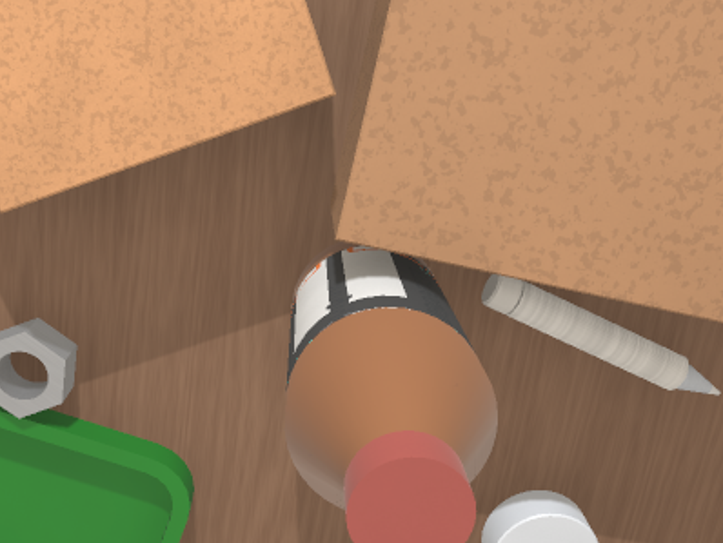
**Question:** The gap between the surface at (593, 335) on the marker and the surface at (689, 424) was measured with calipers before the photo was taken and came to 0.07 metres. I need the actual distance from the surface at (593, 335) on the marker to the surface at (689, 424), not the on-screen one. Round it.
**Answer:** 0.07 metres

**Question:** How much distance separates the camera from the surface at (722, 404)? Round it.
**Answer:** ~0.34 metres

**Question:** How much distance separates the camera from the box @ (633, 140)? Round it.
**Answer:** ~0.24 metres

